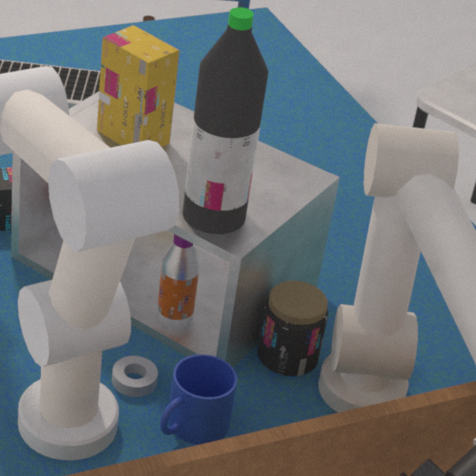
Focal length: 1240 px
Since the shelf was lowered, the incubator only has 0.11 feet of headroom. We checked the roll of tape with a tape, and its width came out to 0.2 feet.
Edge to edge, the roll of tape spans 0.2 feet.
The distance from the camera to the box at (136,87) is 5.6 feet.
